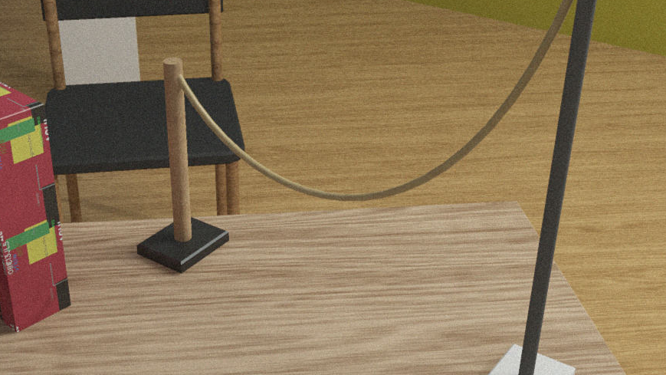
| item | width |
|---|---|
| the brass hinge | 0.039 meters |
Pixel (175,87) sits 0.927 meters from the camera.
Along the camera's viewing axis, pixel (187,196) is 0.991 meters out.
